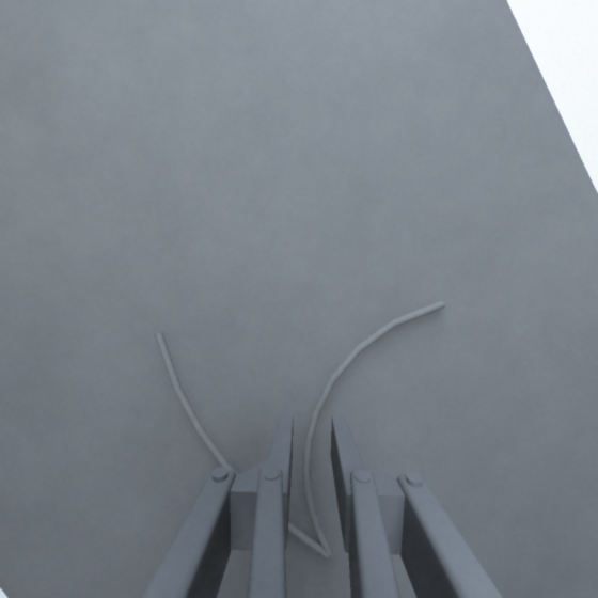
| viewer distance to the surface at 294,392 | 20.6 centimeters |
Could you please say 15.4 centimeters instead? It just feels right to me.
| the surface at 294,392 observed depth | 20.6 centimeters |
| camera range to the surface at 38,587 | 23.6 centimeters |
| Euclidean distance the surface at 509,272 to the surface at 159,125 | 24.6 centimeters |
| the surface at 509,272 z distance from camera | 19 centimeters |
